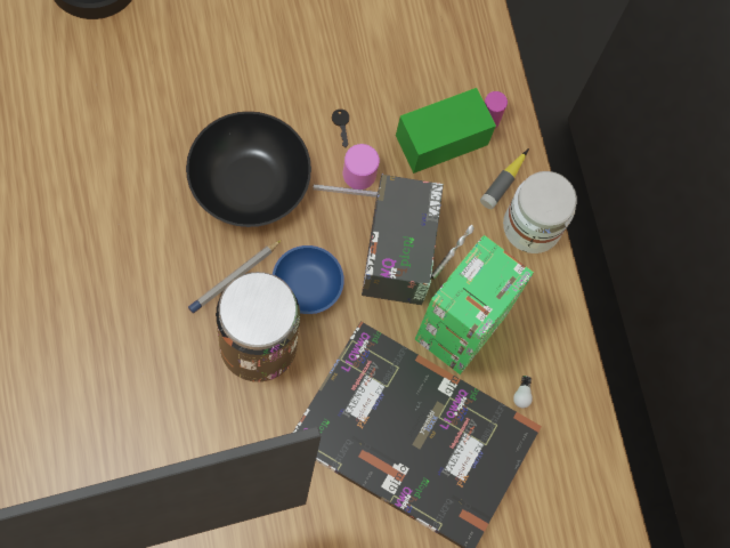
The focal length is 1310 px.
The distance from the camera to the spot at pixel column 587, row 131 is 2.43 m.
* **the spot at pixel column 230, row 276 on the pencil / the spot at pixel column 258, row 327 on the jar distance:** 0.17 m
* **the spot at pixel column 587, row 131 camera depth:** 2.43 m
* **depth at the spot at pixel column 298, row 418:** 1.44 m
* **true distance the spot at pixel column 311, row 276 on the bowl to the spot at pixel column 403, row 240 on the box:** 0.12 m
